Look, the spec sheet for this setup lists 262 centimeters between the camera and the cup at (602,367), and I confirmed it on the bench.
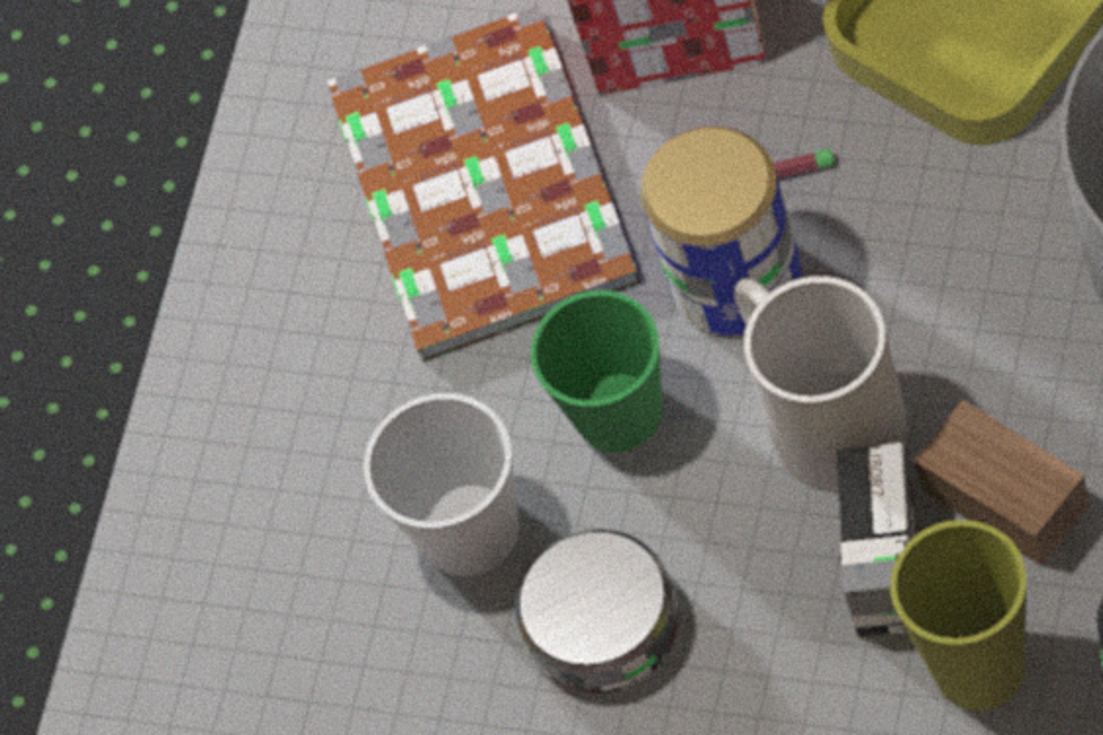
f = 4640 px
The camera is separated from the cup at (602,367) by 262 centimeters.
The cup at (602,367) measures 7 centimeters across.
